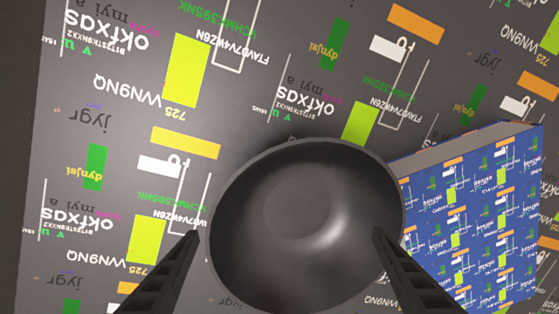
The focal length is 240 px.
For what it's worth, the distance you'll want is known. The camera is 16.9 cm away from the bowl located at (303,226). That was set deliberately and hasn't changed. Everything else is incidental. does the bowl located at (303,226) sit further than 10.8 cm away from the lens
Yep
